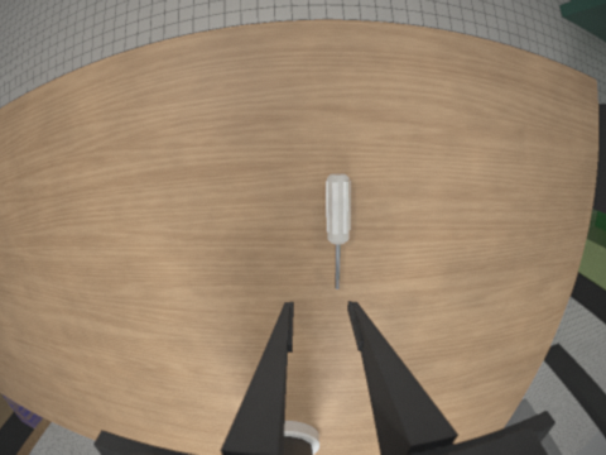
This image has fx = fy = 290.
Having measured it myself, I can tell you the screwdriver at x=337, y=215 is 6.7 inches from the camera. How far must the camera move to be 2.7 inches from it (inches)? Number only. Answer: 4
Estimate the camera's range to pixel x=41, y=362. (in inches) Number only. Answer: 9.7
